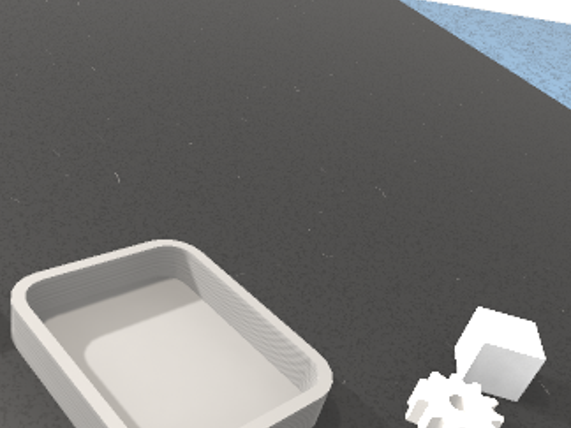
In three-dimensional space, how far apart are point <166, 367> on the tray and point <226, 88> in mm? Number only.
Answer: 480
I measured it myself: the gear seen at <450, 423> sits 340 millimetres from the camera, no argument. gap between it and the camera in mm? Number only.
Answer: 340
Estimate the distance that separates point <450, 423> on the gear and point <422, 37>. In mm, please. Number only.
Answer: 1002
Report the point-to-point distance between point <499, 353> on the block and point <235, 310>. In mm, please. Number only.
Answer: 162
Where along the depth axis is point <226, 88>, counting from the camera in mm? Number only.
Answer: 763
